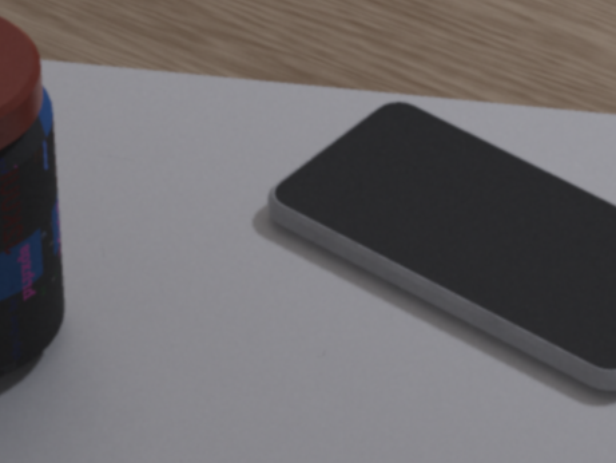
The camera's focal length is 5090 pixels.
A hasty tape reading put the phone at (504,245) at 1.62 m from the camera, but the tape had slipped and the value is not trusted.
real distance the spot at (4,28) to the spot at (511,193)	0.18 m
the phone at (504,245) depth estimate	1.56 m
